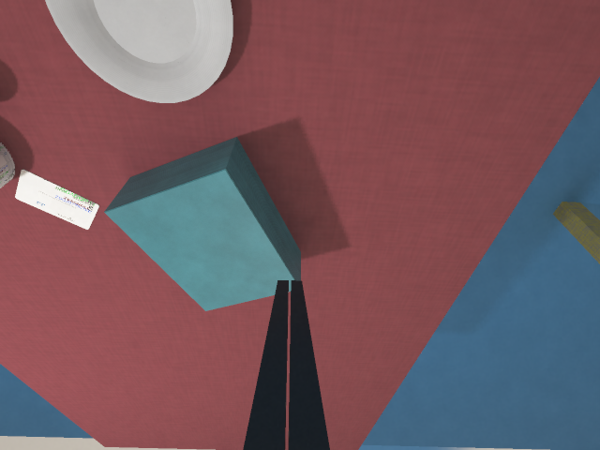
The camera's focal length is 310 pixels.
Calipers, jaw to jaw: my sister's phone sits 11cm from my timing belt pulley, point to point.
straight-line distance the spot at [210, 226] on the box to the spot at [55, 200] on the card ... 22cm.
